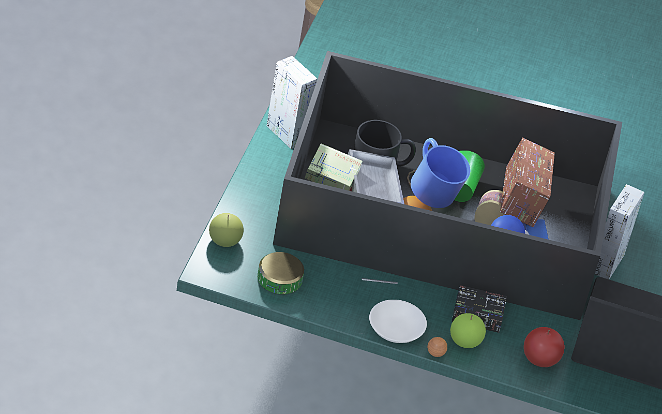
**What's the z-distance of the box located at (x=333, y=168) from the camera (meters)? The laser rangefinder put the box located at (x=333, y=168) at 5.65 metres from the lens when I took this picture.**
5.65

